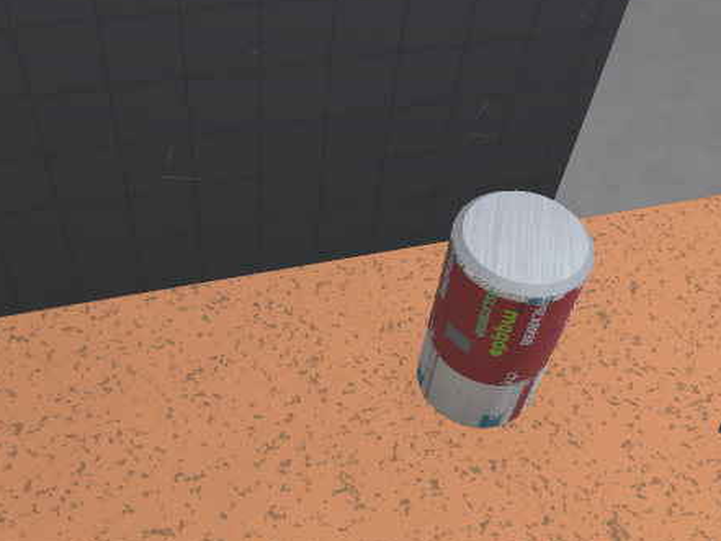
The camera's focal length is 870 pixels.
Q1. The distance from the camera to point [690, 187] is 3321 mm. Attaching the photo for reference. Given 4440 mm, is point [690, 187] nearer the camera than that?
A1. yes

